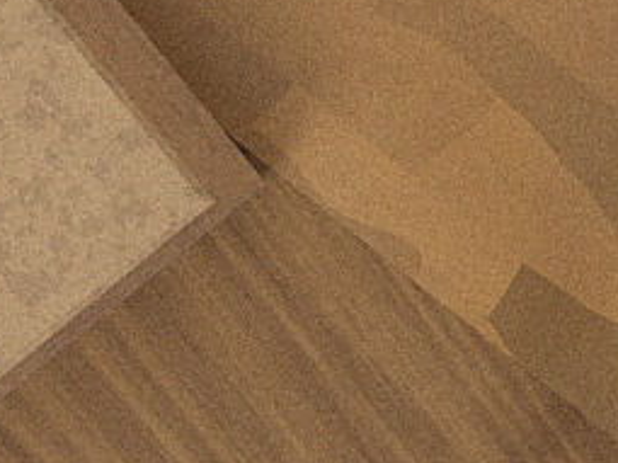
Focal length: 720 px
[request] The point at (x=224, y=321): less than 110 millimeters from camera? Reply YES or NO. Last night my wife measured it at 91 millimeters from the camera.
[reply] YES
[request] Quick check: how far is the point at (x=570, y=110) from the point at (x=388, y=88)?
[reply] 20 millimeters
